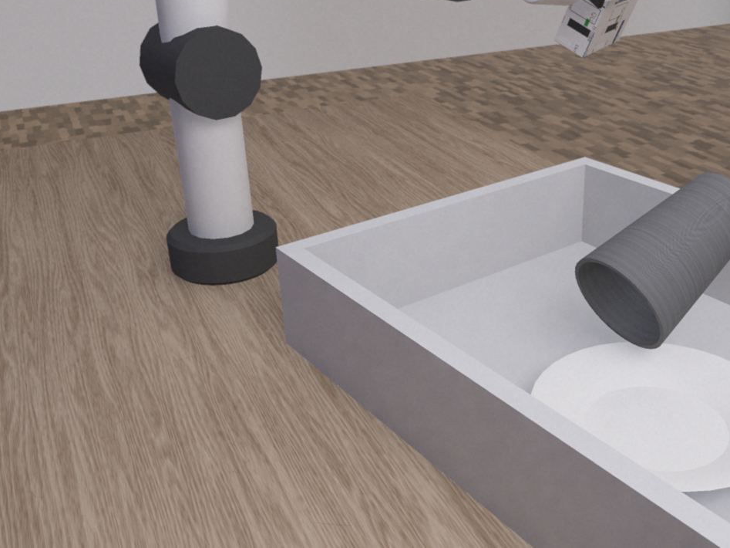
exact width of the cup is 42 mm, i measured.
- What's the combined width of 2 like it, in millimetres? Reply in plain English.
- That would be 84 mm.
